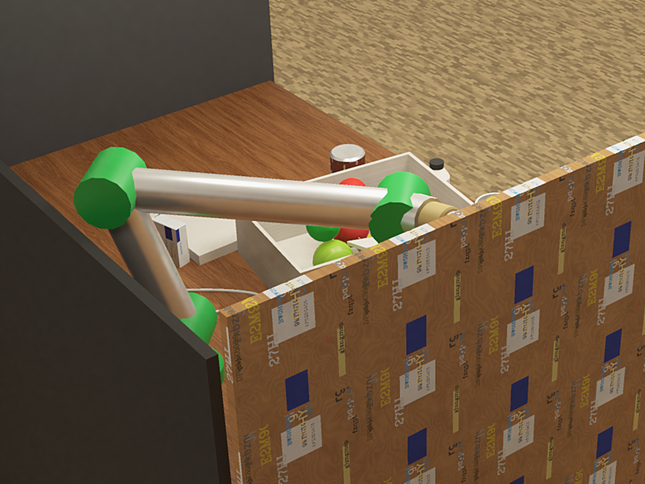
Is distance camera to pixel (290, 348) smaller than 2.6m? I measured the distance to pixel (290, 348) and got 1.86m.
yep
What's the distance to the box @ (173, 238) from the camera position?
roughly 2.69m
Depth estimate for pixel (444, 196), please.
roughly 2.74m
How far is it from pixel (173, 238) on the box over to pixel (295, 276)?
roughly 0.32m
